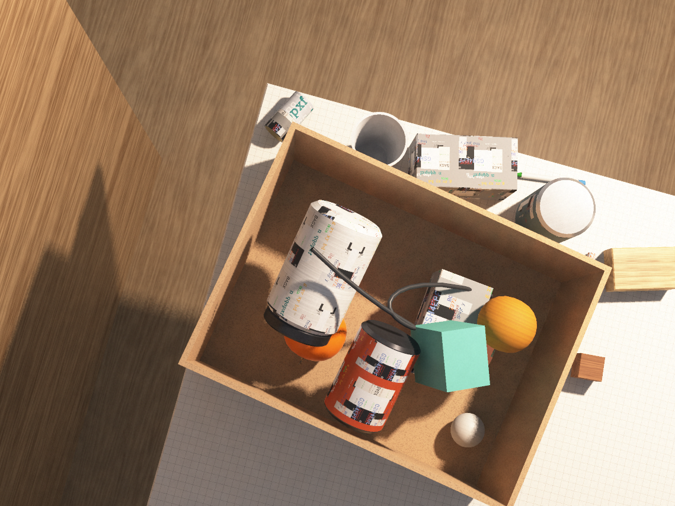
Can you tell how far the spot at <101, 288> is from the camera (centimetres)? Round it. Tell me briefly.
Estimated at 181 centimetres.
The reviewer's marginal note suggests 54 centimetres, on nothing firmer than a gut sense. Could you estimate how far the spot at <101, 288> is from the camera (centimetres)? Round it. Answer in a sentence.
It's 181 centimetres away.
